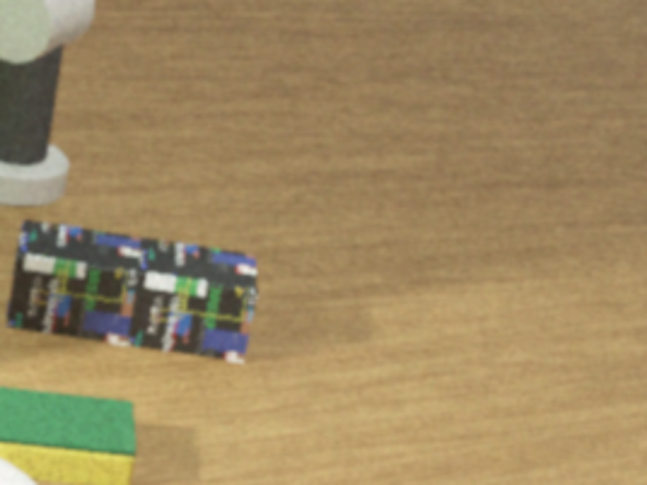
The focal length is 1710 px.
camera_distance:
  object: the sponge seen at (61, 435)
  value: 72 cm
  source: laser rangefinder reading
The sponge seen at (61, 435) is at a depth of 72 cm.
